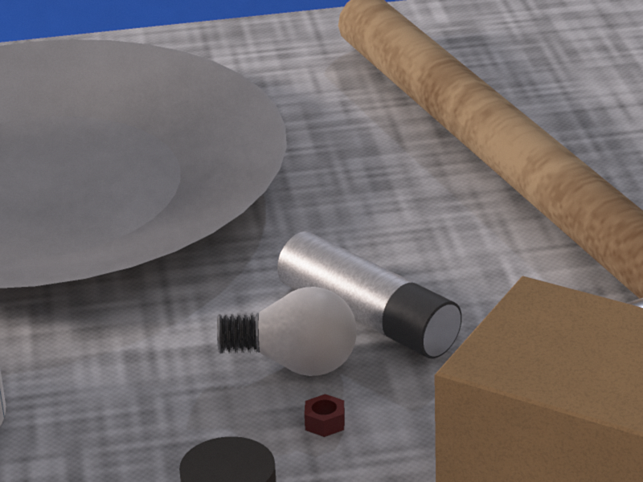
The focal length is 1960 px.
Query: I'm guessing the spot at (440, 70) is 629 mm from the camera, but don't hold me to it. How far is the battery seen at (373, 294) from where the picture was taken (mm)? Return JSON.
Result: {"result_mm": 672}
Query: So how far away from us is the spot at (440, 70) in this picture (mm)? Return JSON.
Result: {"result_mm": 800}
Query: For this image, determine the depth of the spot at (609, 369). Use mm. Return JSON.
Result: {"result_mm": 545}
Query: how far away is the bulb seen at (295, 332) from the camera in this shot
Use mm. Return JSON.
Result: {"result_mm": 646}
